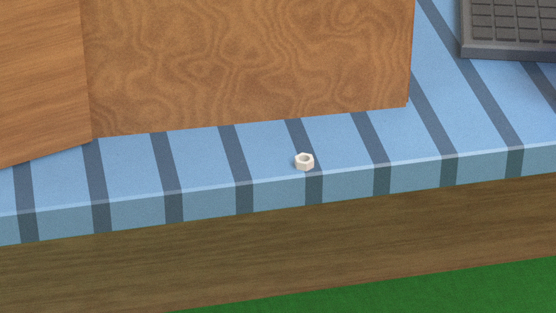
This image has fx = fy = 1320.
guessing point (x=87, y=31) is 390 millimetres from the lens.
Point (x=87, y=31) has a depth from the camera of 943 millimetres.
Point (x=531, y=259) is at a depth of 2234 millimetres.
